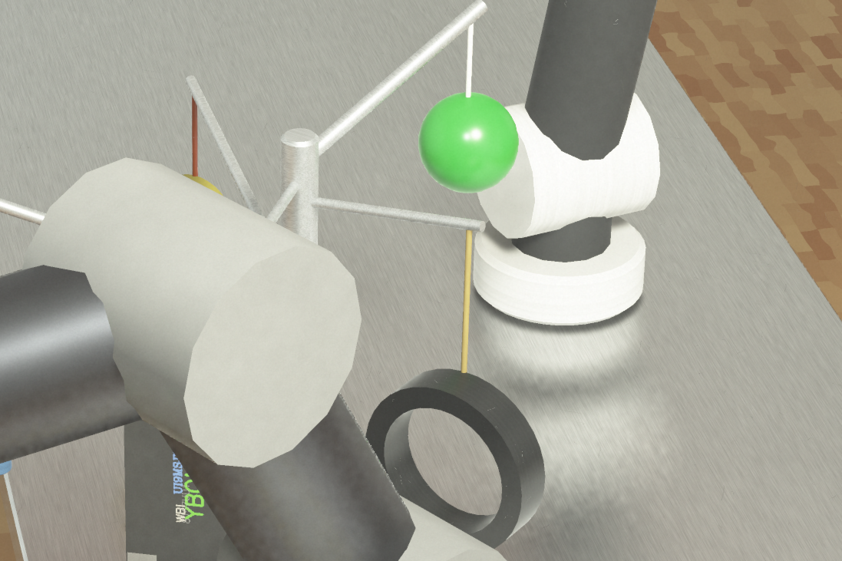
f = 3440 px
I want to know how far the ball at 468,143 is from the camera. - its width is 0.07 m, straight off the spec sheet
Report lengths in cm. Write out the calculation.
True span ~ 7.0 cm (your figure)
Edge pixels: (418, 142), (518, 142)
Span in the image = 518 - 418 = 100 px
Depth = focal length * true span / span in the image = 3440 * 7.0 / 100 = 240.8 cm
